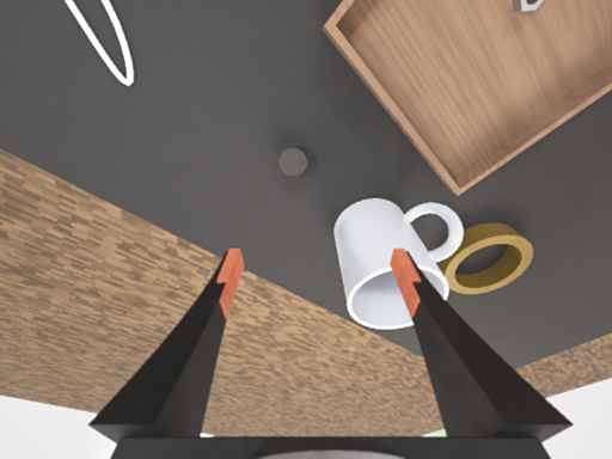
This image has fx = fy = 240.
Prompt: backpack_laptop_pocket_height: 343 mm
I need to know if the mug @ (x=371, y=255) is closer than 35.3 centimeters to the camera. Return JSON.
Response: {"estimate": true}

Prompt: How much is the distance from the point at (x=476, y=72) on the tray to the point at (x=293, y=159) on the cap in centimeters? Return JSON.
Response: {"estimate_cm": 16.4}

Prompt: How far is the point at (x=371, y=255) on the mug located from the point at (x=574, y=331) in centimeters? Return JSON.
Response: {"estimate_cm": 50.7}

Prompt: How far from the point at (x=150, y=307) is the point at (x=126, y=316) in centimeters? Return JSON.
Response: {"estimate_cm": 24.7}

